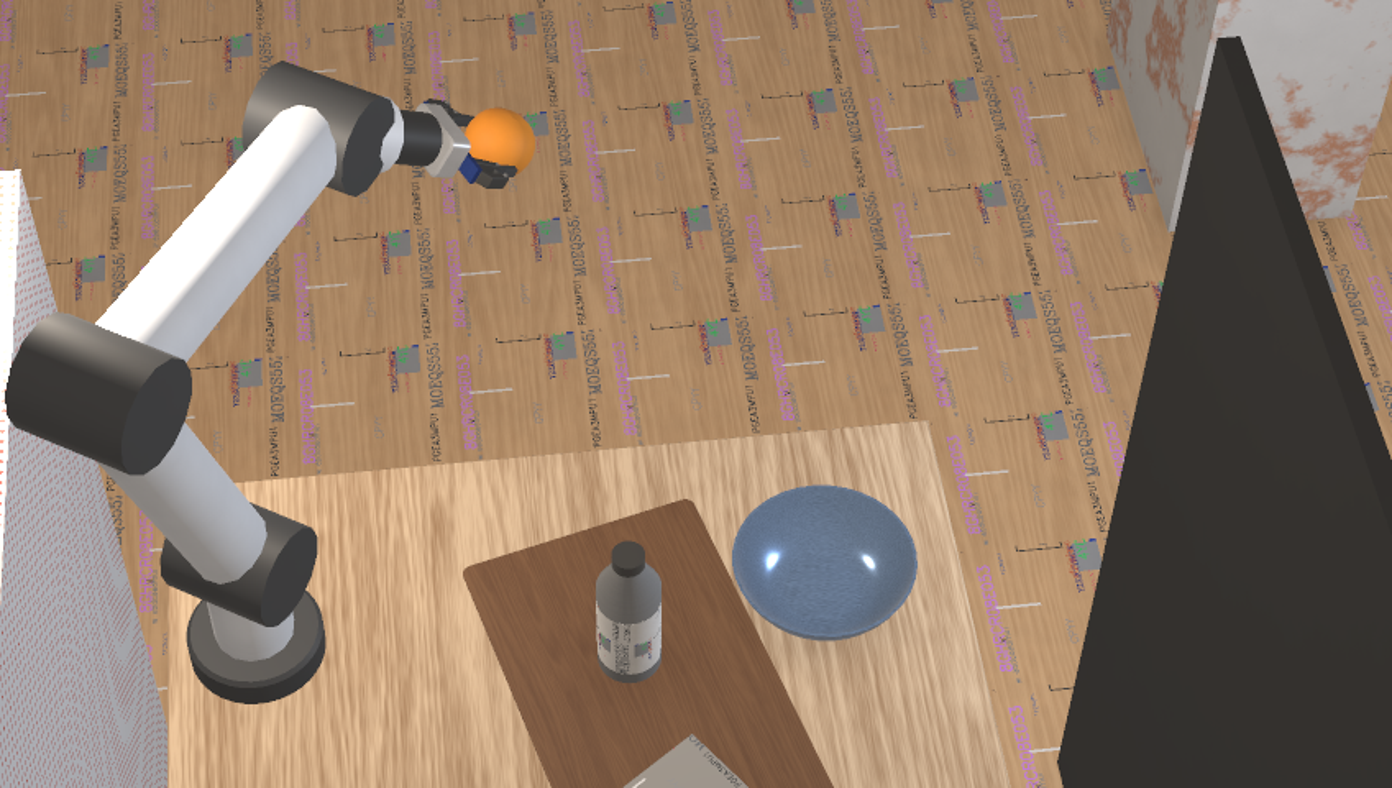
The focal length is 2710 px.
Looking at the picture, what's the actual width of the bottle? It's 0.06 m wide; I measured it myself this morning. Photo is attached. According to the information above, 0.06 m.
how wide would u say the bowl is 0.18 m
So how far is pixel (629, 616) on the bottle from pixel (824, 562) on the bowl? I get 0.26 m.
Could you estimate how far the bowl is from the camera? 2.7 m from the camera.
